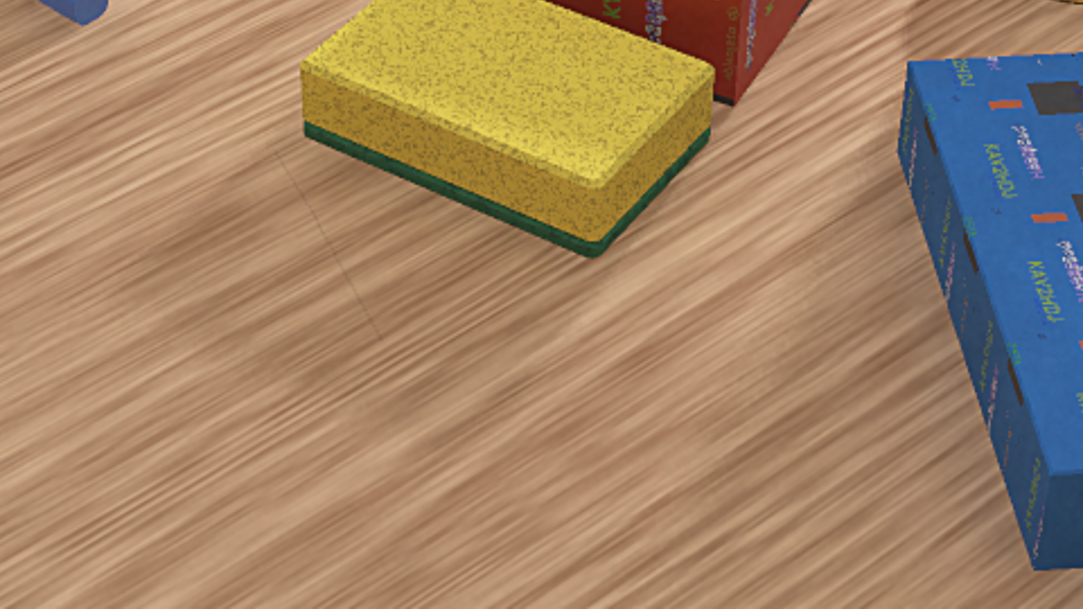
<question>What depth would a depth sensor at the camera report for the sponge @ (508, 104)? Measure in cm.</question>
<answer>82.8 centimetres</answer>
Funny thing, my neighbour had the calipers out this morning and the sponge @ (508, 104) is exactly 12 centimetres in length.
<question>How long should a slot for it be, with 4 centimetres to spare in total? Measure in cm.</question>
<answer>16 centimetres</answer>
